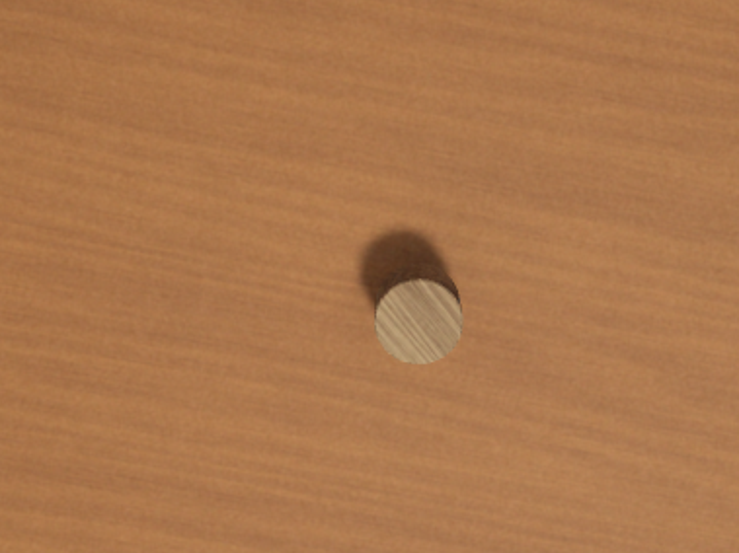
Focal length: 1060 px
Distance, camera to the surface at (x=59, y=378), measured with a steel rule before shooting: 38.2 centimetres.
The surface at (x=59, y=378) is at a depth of 38.2 centimetres.
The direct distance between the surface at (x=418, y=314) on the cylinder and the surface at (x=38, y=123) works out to 14.3 centimetres.
